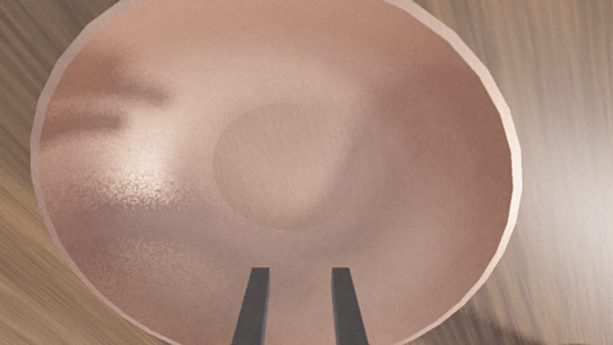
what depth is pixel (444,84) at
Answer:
13 cm.
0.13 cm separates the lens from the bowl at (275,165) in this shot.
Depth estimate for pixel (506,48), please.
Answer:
Estimated at 15.7 cm.
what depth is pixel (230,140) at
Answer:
Maybe 17.8 cm.
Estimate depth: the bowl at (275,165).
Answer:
I think there's been a mix-up: it looks like 18.5 cm, not 0.13 cm.
